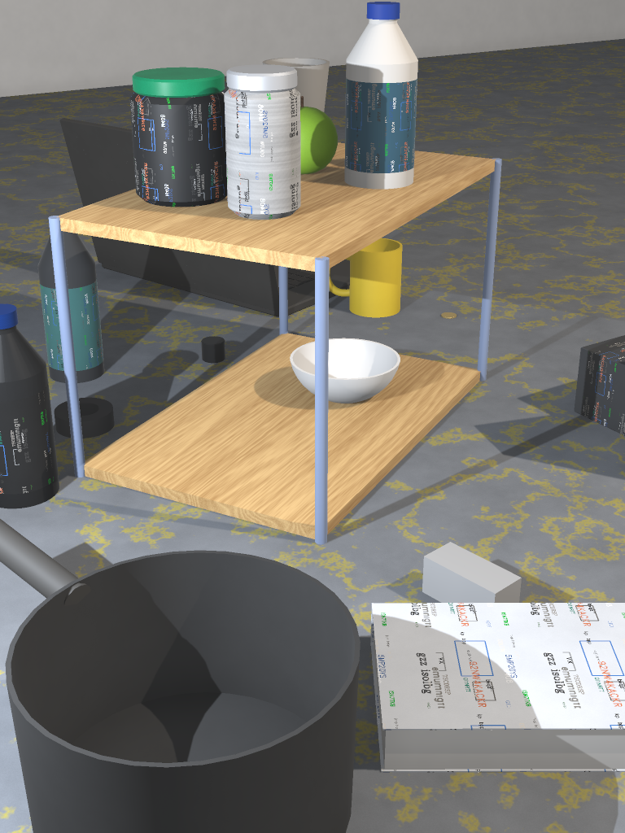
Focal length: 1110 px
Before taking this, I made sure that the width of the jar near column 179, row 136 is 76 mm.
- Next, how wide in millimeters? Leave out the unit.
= 76
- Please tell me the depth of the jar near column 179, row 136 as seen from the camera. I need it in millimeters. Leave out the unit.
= 902
